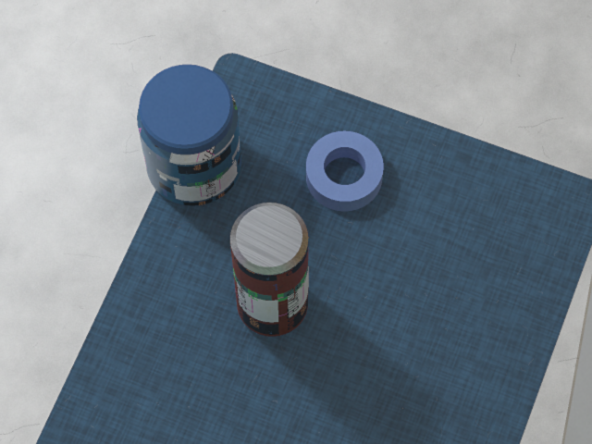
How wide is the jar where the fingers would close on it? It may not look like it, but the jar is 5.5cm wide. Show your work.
Real size ~ 5.5 cm (from the question)
So the width is 5.5 cm.
